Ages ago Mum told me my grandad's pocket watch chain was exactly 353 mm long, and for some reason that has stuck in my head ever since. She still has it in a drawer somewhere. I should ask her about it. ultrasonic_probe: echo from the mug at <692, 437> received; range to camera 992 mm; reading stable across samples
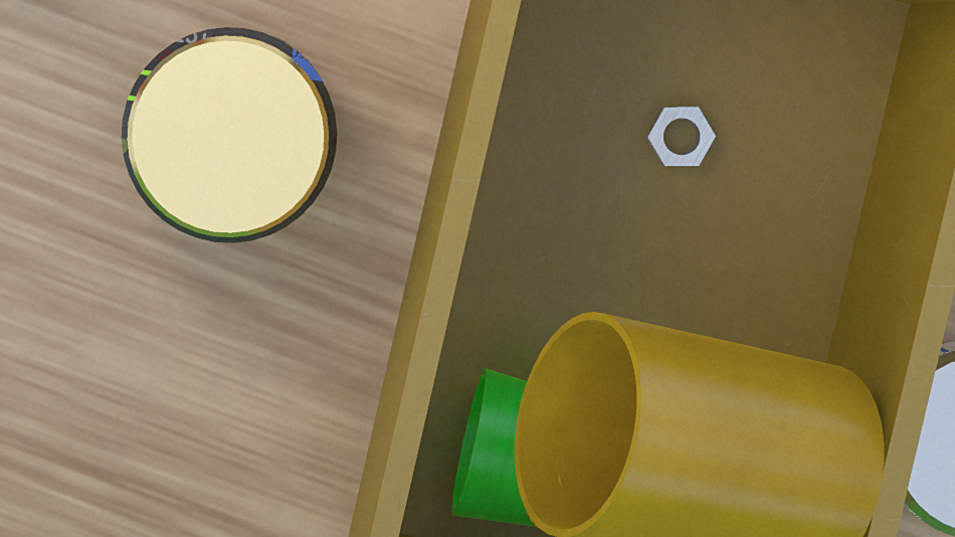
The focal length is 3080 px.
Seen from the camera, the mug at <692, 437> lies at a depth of 992 mm.
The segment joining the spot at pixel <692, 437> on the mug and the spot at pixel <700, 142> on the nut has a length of 189 mm.
